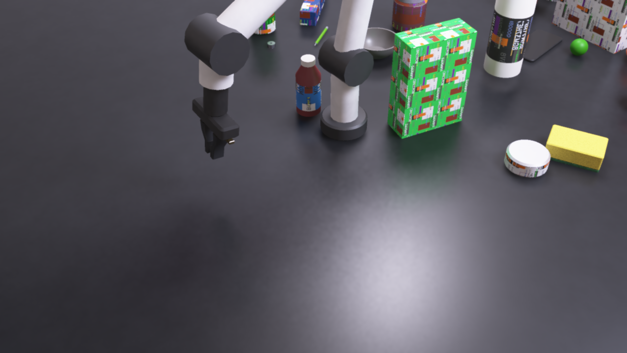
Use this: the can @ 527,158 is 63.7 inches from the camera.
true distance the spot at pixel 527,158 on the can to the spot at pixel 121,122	42.3 inches
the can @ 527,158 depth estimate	63.7 inches
